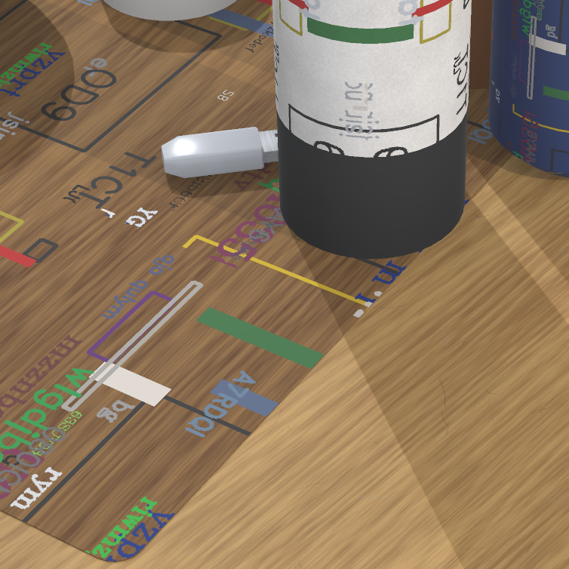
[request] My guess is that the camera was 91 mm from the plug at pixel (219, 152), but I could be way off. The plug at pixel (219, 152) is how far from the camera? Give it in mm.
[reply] 727 mm
